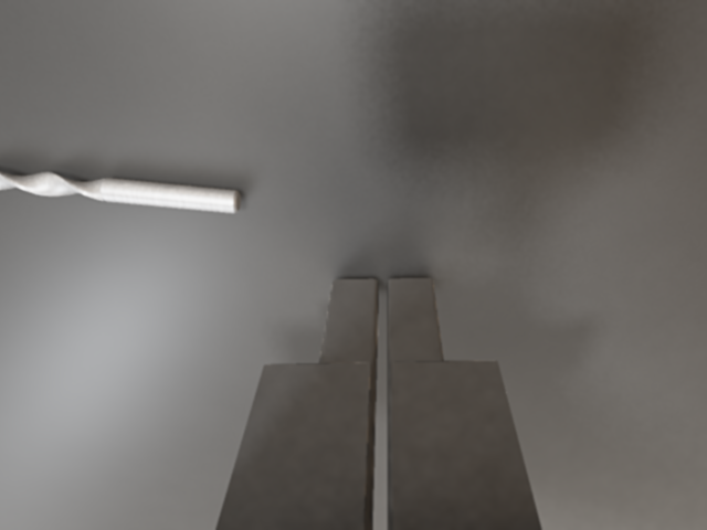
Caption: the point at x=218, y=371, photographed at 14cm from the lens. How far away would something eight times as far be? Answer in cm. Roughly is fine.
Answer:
Going by the figure you gave, it's 112cm.
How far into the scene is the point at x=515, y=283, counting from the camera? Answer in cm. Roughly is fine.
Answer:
That's 11cm.
